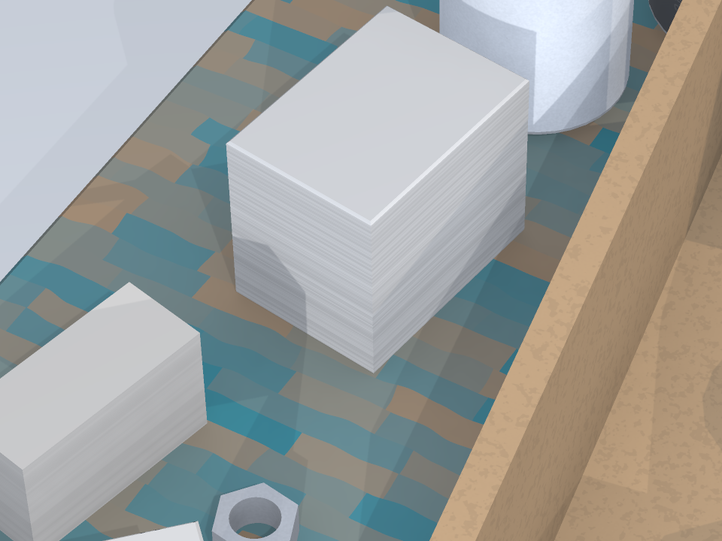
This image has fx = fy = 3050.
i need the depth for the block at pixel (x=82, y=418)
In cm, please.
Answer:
around 73 cm
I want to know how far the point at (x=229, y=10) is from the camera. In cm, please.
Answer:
around 193 cm
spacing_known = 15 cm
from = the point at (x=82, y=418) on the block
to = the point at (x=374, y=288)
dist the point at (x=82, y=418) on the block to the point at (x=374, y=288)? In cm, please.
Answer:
15 cm
